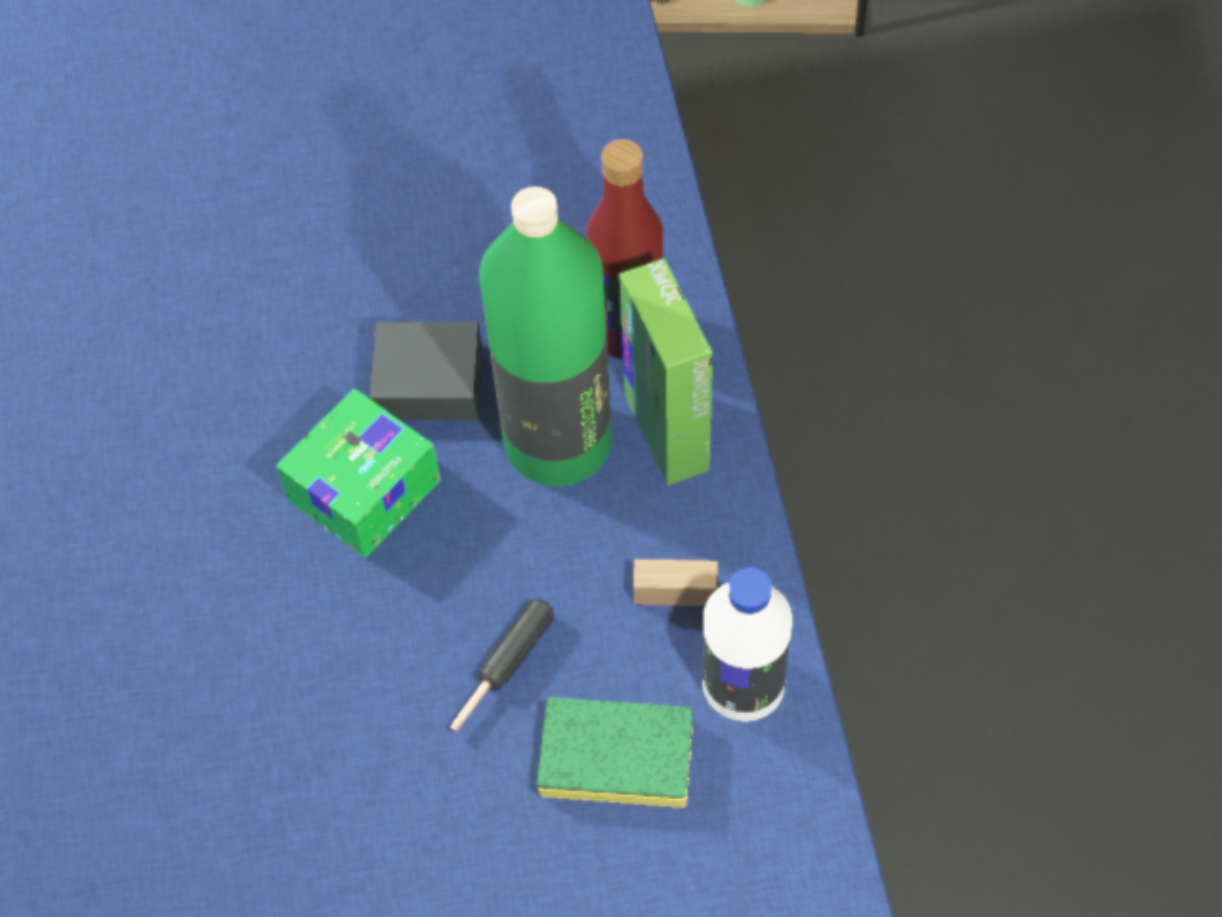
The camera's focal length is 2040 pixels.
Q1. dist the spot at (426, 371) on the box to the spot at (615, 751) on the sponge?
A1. 0.36 metres

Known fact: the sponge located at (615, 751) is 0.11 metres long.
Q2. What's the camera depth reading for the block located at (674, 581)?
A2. 1.61 metres

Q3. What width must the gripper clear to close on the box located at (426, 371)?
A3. 0.09 metres

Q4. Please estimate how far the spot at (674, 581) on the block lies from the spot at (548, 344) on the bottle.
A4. 0.23 metres

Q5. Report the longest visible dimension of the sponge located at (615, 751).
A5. 0.11 metres

